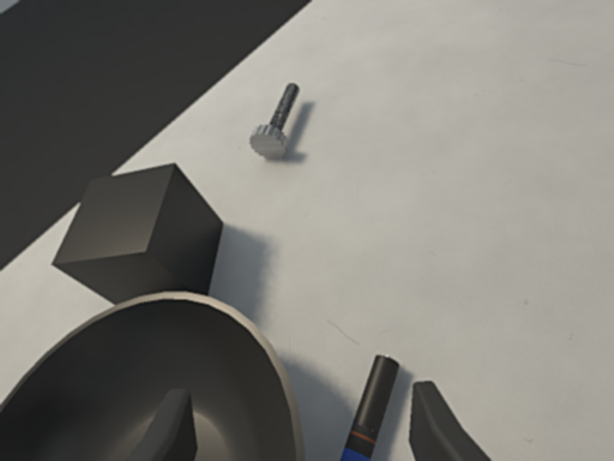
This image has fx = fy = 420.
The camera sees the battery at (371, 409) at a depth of 15.8 centimetres.
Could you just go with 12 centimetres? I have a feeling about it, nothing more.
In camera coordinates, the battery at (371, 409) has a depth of 15.8 centimetres.
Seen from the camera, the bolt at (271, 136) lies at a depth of 25.5 centimetres.
